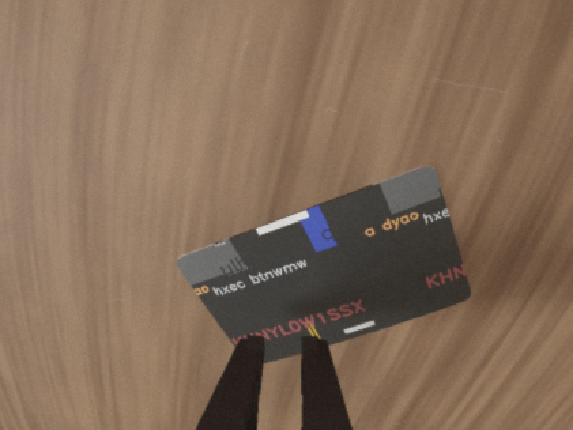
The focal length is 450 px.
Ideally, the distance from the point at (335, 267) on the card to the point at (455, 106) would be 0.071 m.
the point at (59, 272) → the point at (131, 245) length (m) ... 0.036
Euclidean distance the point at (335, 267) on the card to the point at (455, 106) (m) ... 0.061
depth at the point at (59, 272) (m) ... 0.151
